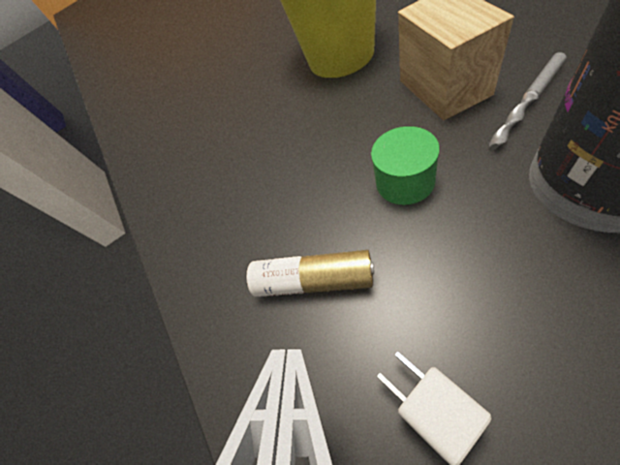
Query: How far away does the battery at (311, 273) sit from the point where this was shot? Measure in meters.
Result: 0.174 meters
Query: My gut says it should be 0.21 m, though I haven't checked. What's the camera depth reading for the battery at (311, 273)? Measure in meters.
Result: 0.174 meters
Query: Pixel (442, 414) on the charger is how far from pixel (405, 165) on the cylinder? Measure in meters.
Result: 0.123 meters
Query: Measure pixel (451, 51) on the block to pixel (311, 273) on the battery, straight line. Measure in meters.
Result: 0.151 meters
